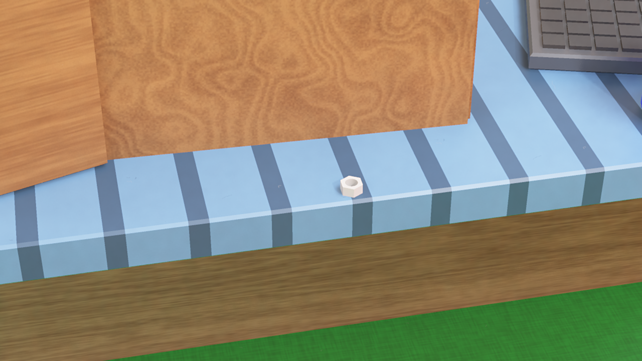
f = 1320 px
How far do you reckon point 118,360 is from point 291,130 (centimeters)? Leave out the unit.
116.9

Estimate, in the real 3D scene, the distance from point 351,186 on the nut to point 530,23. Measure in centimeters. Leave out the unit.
24.2

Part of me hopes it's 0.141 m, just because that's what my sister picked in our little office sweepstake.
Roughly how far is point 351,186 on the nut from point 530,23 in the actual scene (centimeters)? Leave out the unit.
24.2

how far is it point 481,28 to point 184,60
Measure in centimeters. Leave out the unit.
27.6

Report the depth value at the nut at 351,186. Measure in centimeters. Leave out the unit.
83.4

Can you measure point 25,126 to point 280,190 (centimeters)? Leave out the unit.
16.4

